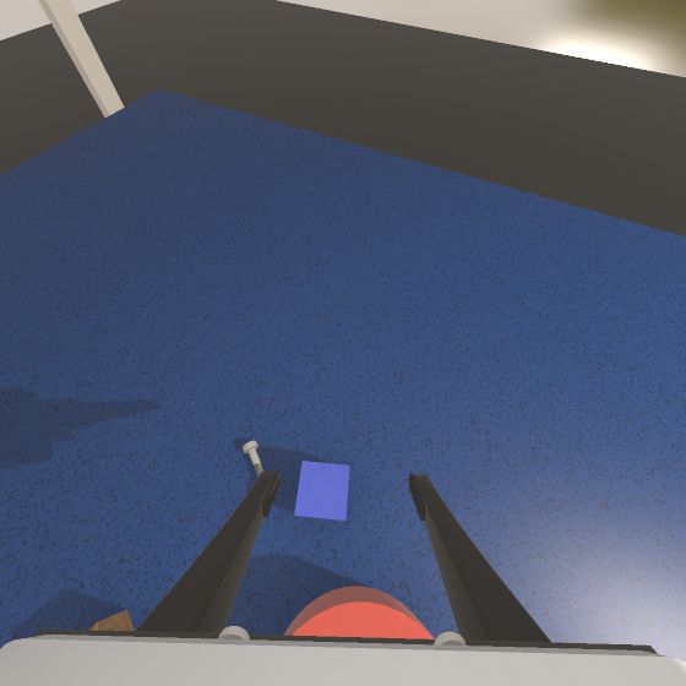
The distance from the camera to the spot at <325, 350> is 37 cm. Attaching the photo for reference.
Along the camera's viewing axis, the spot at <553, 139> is 261 cm out.
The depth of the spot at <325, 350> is 37 cm.
